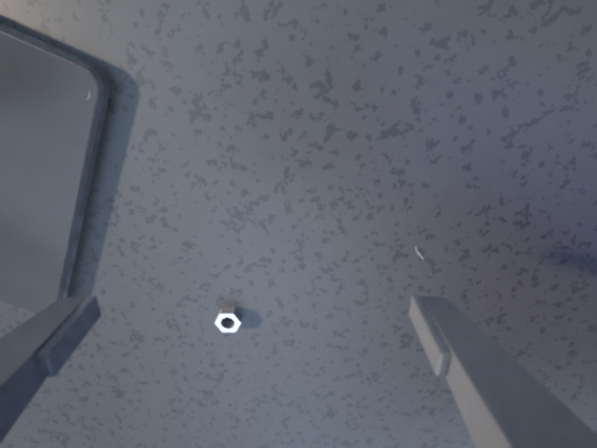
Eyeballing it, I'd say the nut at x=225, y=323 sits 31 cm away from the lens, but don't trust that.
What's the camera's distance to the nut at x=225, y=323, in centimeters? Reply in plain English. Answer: Estimated at 21.1 cm.
